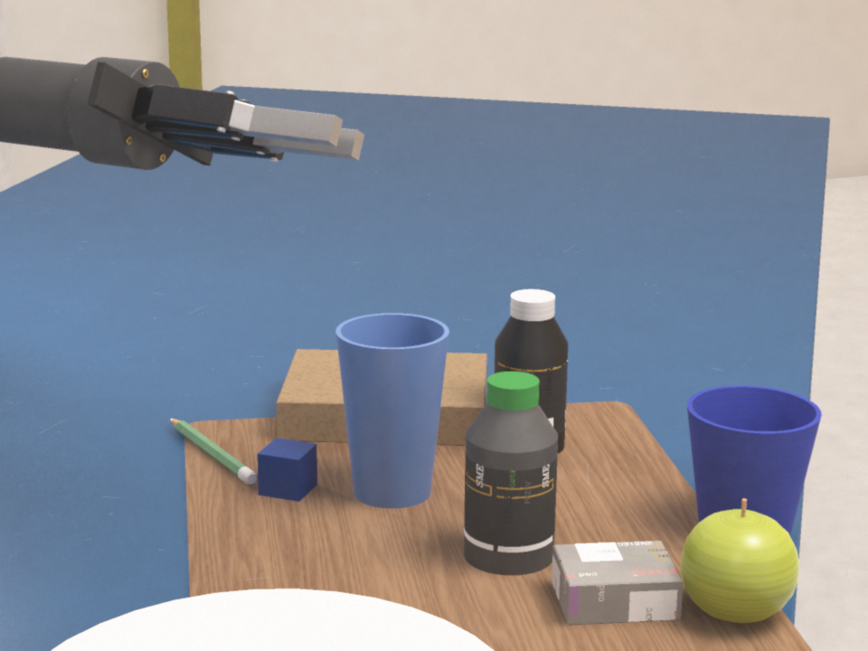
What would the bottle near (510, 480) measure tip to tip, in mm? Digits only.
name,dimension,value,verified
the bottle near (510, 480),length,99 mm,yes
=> 99
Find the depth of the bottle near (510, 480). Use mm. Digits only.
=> 791
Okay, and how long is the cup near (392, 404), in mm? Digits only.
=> 105
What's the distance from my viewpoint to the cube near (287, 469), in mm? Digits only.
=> 883
